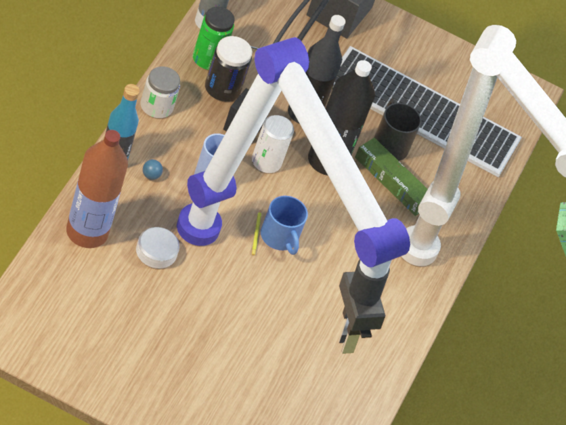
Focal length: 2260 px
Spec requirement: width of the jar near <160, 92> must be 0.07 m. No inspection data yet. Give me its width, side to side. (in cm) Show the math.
Depth: about 477.9 cm
Edge pixels: (144, 87), (176, 96)
Apparent size = sqrt((176 - 144)^2 + (96 - 87)^2) = 33 px
True size = depth * apparent size / focal length = 477.9 * 33 / 2260 = 7.0 cm
